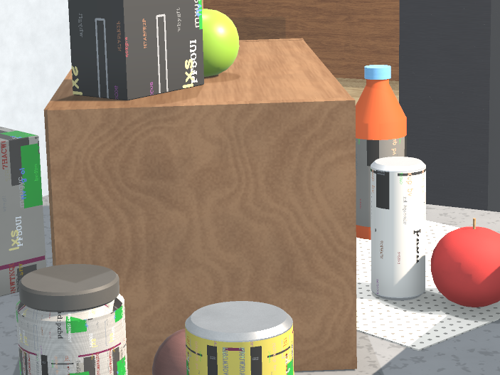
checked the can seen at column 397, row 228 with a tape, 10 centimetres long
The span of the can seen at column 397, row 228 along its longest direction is 10 centimetres.
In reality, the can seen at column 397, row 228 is 3.7 centimetres wide.
